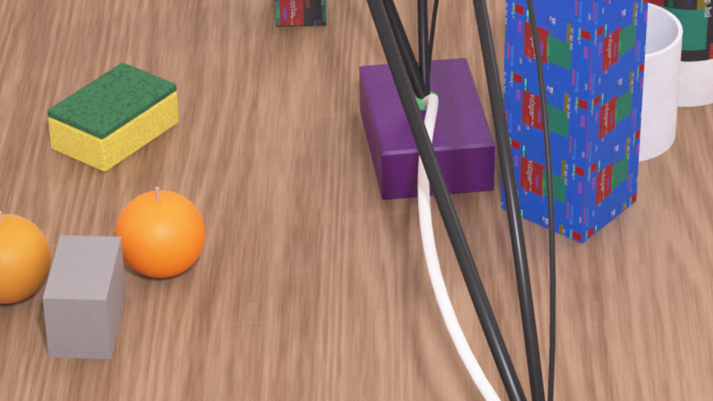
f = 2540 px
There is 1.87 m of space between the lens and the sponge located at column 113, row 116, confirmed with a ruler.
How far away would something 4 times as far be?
That would be 7.48 m.

